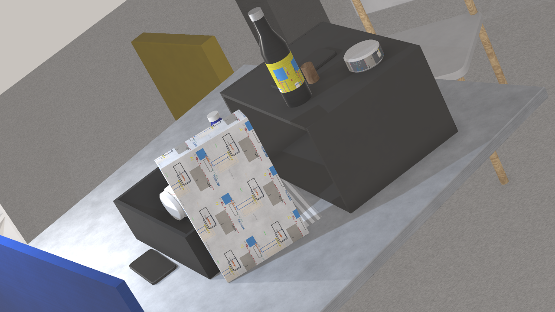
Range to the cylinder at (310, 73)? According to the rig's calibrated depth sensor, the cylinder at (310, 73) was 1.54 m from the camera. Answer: Using the given value, 1.54 m.
